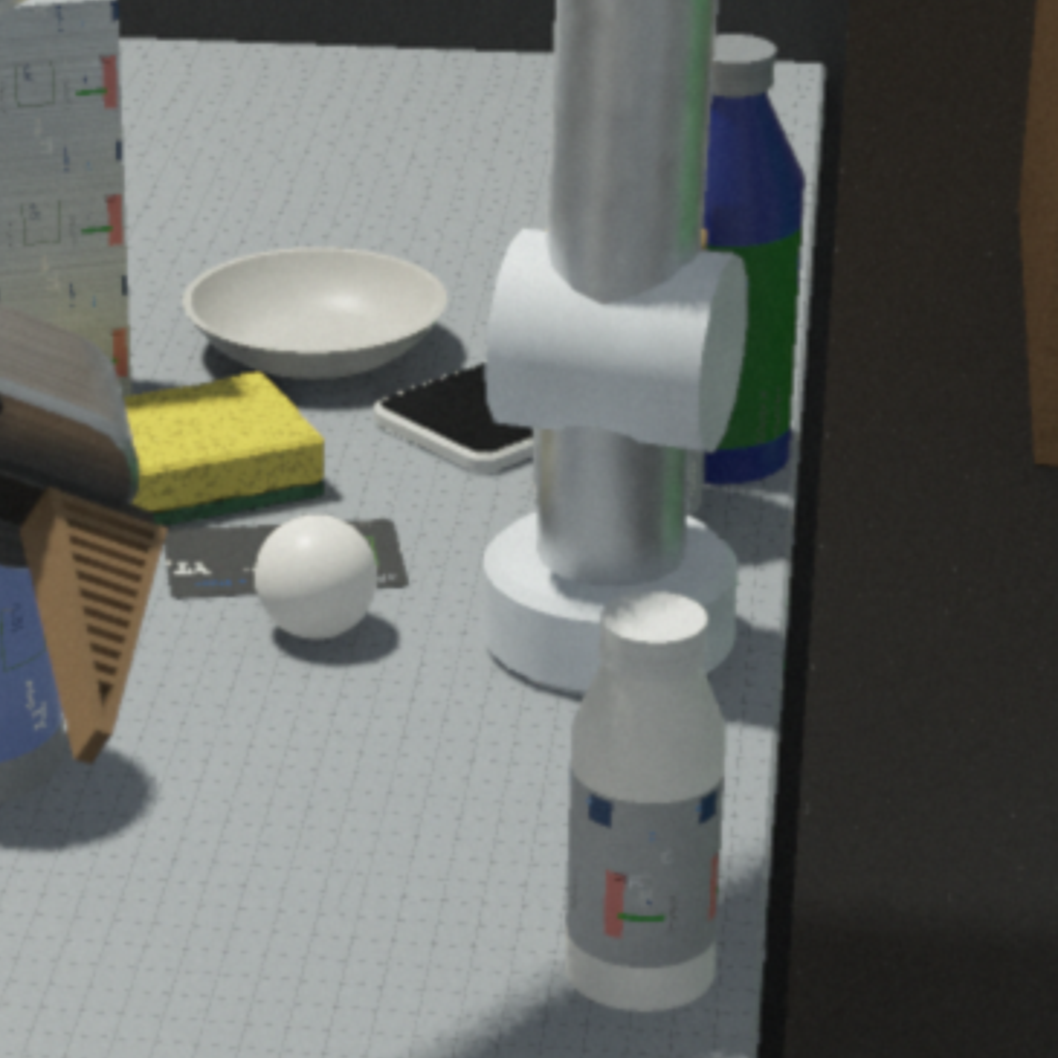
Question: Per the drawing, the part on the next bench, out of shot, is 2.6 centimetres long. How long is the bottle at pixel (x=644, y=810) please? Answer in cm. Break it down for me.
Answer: Depth: about 105.9 cm
Edge pixels: (636, 1010), (655, 593)
Apparent size = sqrt((655 - 636)^2 + (1010 - 593)^2) = 417 px
Focal length: about 3670 px
True size = depth * apparent size / focal length = 105.9 * 417 / 3670 = 12.0 cm
